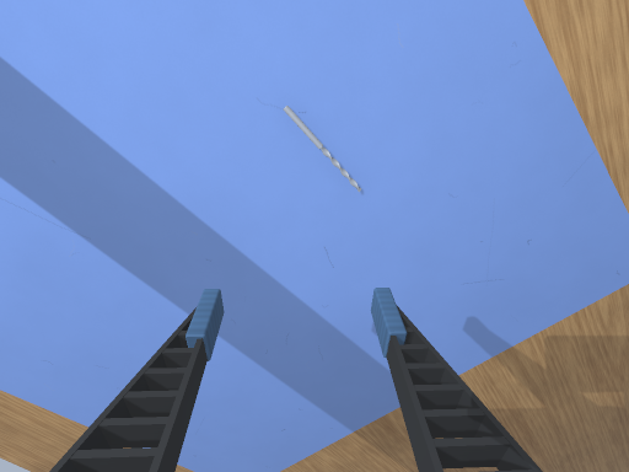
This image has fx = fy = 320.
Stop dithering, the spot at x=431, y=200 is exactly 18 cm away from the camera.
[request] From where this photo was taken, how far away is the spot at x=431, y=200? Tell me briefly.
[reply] The spot at x=431, y=200 sits 18 cm from the camera.
